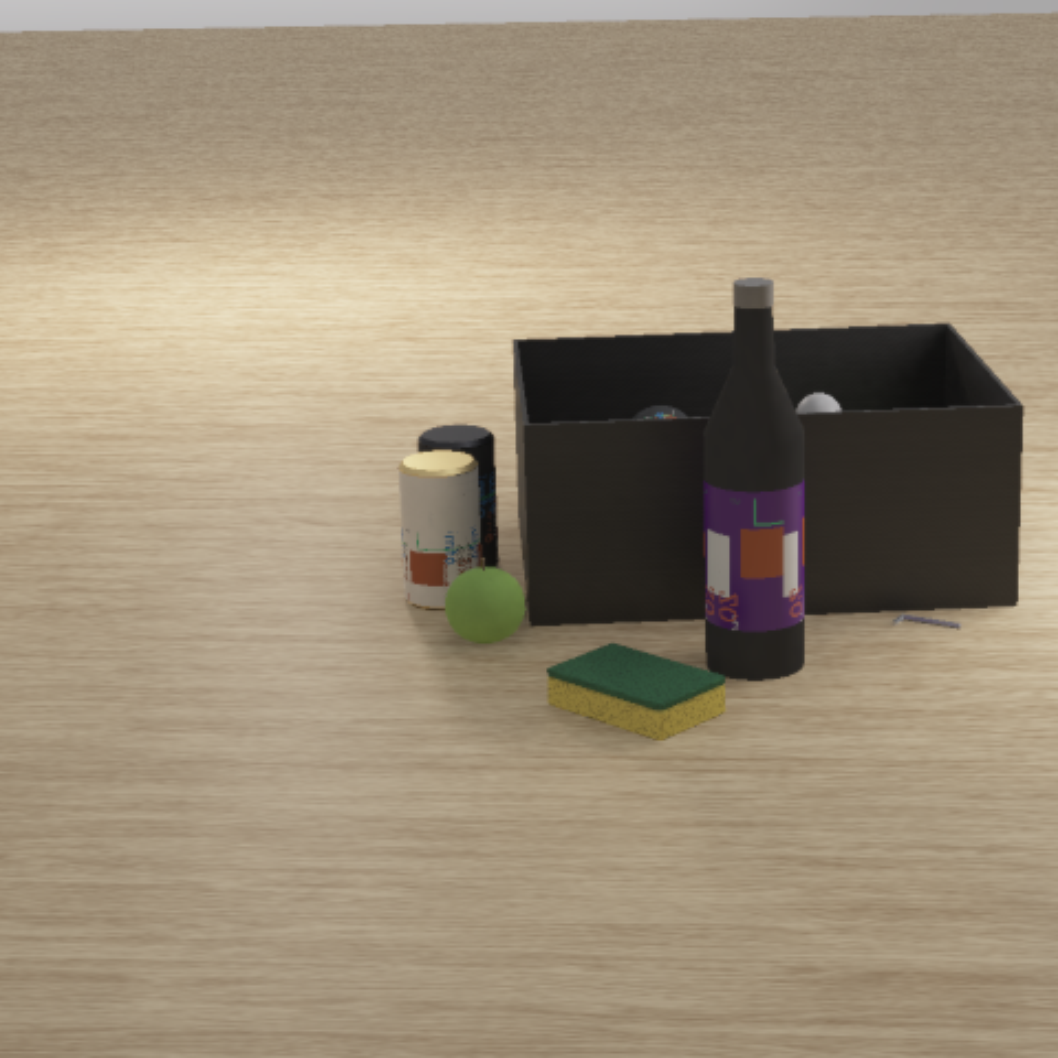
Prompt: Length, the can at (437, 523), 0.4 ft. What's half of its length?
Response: 0.2 ft

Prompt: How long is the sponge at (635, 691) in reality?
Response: 0.4 ft

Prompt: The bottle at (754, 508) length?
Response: 0.9 ft

